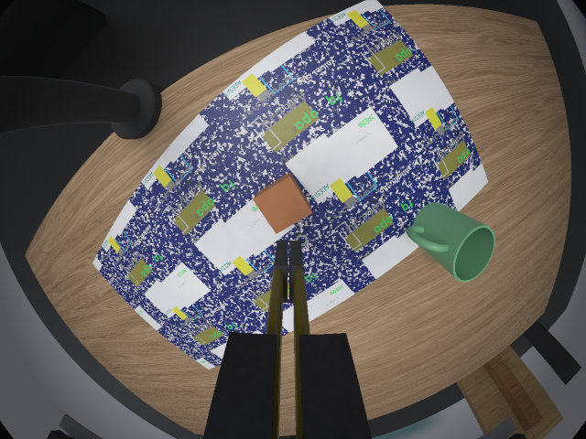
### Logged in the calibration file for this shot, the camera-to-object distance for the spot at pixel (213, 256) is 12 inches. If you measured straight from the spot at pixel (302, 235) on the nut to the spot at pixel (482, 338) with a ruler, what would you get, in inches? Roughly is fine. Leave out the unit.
25

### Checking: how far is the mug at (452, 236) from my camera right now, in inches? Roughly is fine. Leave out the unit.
8

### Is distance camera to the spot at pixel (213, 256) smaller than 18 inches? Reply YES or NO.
YES

